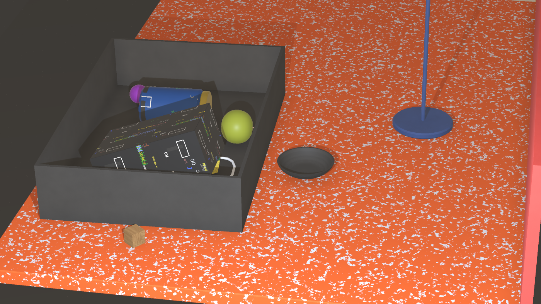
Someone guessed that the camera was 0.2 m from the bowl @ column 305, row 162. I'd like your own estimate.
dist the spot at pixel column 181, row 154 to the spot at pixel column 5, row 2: 3.2 m
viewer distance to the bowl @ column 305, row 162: 2.8 m
